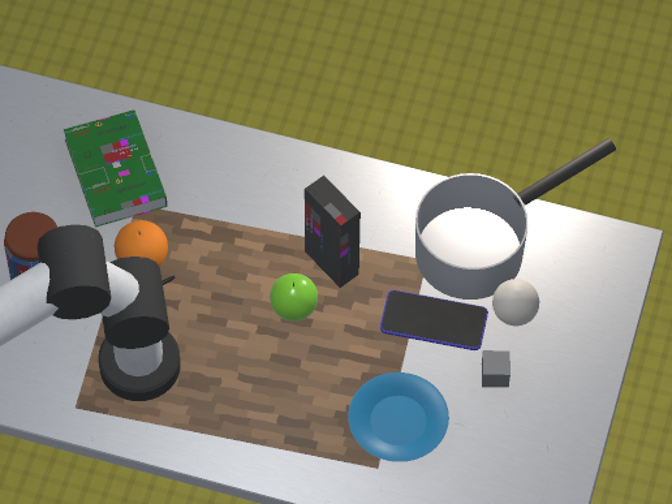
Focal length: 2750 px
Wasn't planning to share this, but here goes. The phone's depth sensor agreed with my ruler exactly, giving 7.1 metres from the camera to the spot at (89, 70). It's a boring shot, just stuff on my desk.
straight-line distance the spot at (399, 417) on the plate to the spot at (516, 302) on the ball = 0.3 metres.
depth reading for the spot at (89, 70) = 7.1 metres.
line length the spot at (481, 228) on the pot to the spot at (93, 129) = 0.8 metres.
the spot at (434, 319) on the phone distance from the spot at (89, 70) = 2 metres.
